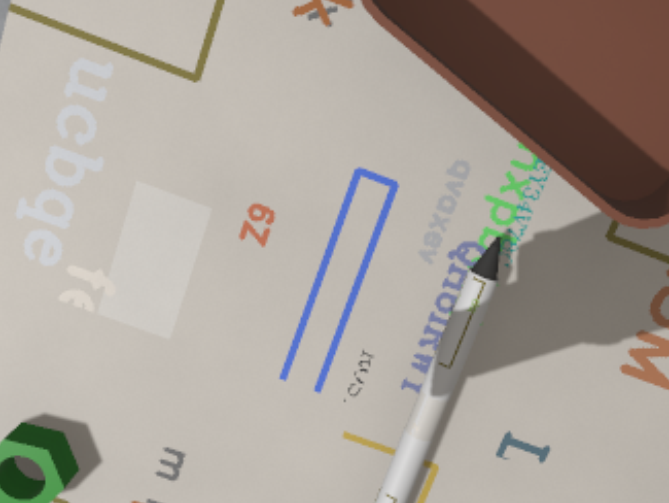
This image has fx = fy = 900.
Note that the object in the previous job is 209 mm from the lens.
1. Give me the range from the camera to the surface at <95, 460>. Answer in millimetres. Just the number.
242
